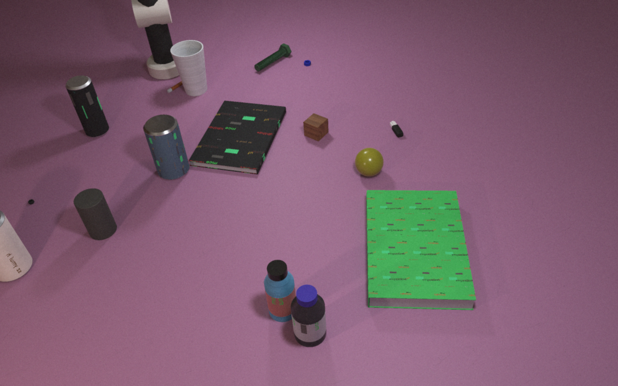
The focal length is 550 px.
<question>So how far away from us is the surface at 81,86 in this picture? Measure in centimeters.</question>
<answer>around 114.3 cm</answer>
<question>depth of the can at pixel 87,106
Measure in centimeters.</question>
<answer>around 117.2 cm</answer>
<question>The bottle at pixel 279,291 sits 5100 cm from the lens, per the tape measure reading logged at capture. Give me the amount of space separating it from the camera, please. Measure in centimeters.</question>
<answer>It looks closer to 81 cm, so I'd double-check that 5100 cm.</answer>
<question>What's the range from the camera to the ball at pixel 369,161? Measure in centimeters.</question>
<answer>around 105.6 cm</answer>
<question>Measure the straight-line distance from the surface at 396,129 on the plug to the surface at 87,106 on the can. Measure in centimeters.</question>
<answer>around 66.5 cm</answer>
